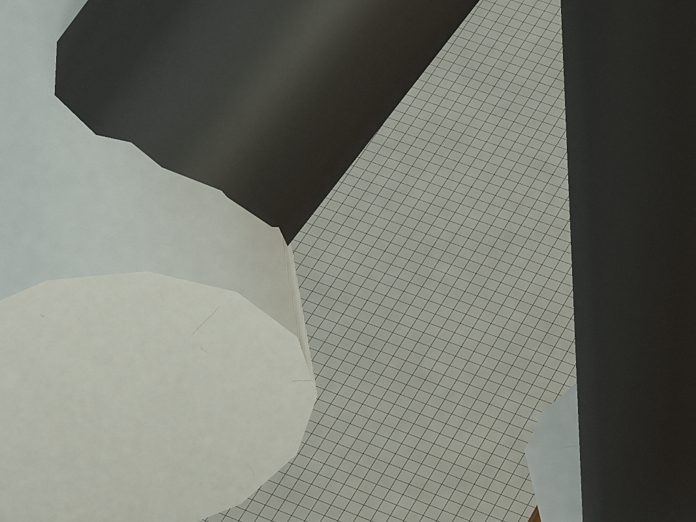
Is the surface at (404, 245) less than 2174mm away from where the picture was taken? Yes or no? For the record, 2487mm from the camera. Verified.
no
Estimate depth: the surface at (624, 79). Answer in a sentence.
The camera is 853mm from the surface at (624, 79).
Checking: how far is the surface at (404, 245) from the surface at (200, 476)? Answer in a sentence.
I get 1733mm.
